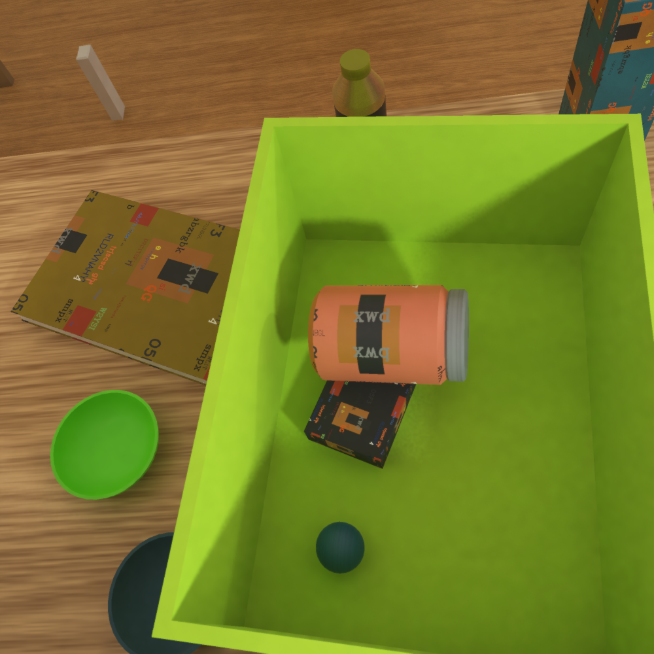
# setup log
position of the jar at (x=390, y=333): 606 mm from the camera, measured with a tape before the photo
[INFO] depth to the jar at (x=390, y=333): 606 mm
